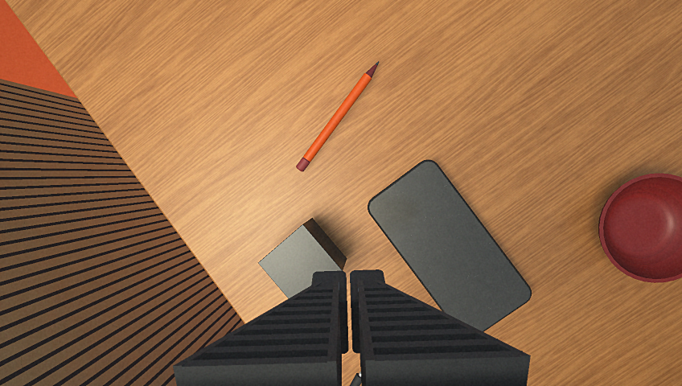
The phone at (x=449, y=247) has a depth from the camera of 36 cm.
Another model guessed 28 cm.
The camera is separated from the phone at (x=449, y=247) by 36 cm.
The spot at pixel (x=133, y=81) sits 38 cm from the camera.
